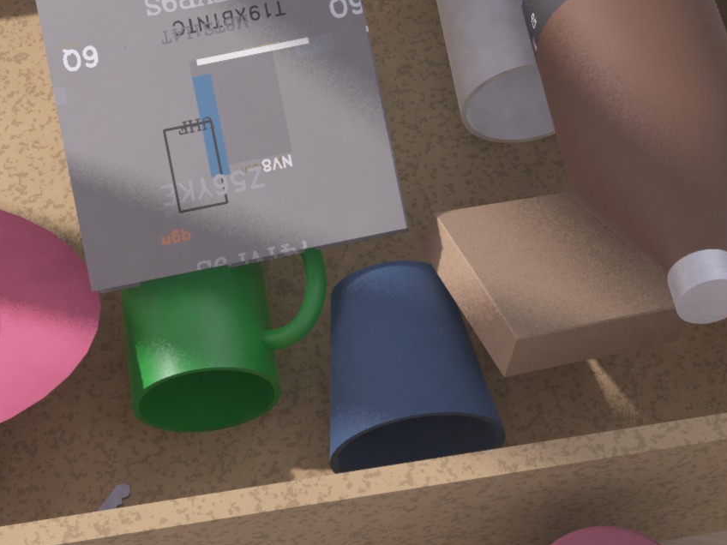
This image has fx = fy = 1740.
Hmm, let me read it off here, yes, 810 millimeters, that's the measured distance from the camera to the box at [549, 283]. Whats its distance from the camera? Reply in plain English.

That's 810 millimeters.

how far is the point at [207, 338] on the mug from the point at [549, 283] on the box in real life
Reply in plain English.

I get 162 millimeters.

